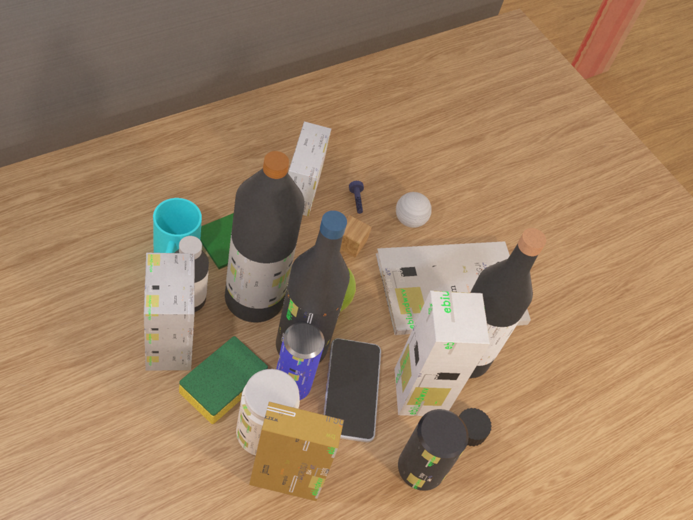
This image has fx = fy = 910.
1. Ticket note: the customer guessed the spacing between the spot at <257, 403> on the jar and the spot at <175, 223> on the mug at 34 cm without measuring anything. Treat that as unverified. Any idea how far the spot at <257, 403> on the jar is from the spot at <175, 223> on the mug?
About 35.8 cm.
